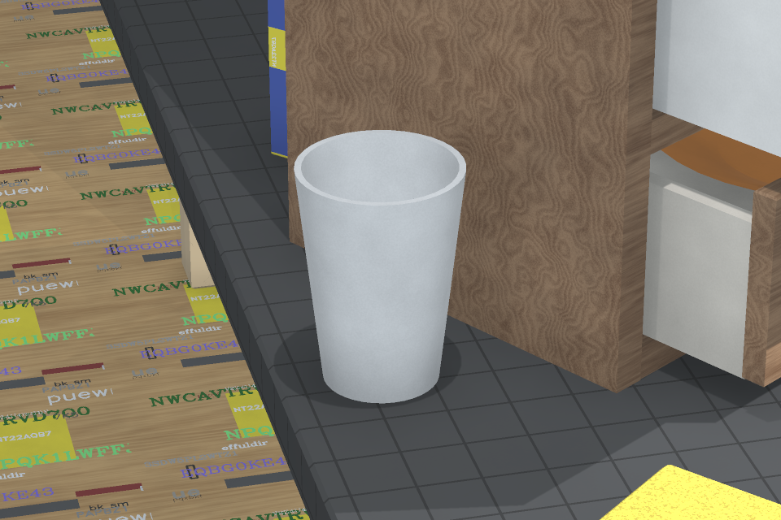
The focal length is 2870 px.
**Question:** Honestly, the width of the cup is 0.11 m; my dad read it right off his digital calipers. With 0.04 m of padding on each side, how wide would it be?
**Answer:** 0.19 m

